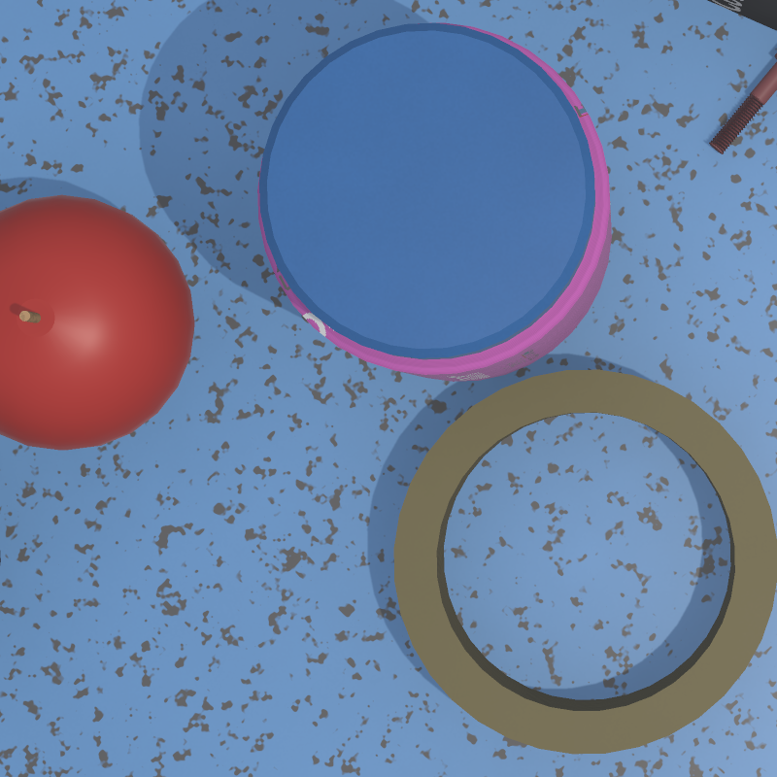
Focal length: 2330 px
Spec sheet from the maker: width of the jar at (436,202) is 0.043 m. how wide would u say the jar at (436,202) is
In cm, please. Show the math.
Actual size ≈ 4.3 cm (as stated)
No estimate is needed, so the answer is 4.3 cm.
